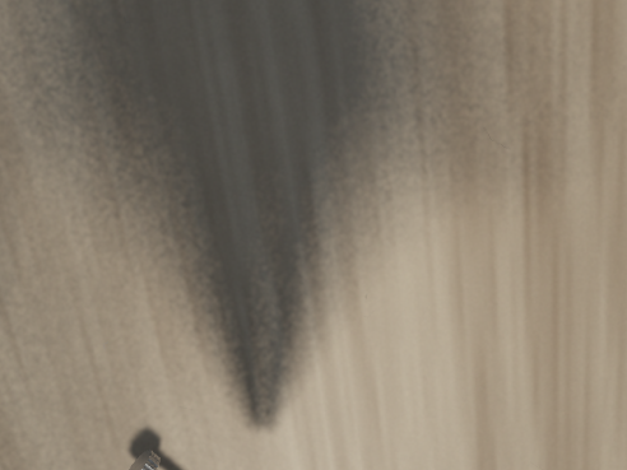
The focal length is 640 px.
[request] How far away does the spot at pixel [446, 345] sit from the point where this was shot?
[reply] About 16.6 cm
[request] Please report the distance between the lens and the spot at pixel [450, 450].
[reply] About 17.6 cm
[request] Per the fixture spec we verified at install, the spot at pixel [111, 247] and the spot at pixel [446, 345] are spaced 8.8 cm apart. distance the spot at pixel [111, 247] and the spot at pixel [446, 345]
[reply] 8.8 cm
